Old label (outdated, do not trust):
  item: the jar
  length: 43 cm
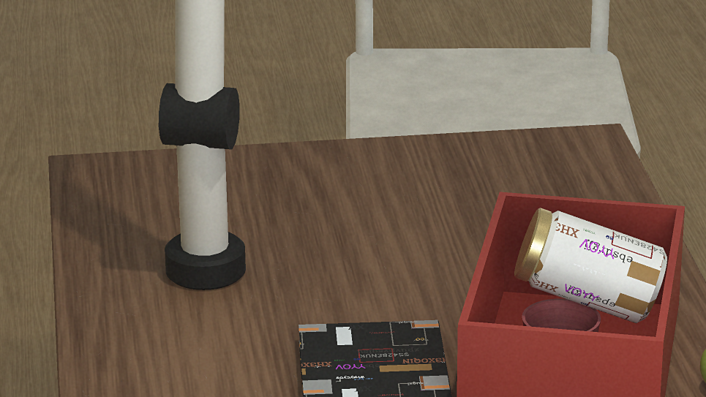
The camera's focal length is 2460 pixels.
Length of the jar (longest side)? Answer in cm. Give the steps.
Distance ≈ 245.6 cm
Edge pixels: (523, 241), (659, 289)
Apparent size = sqrt((659 - 523)^2 + (289 - 241)^2) = 144 px
Real size = distance * apparent size / focal length = 245.6 * 144 / 2460 = 14.4 cm
